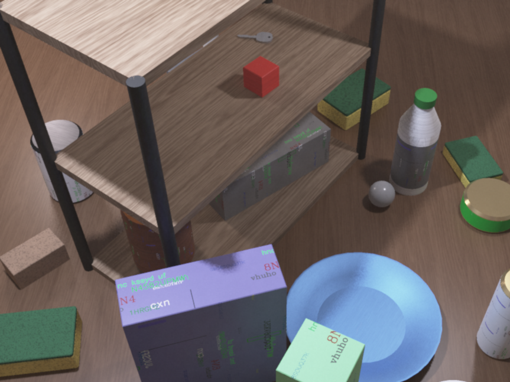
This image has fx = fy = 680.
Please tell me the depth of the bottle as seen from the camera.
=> 38 inches
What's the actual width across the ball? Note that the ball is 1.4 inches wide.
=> 1.4 inches
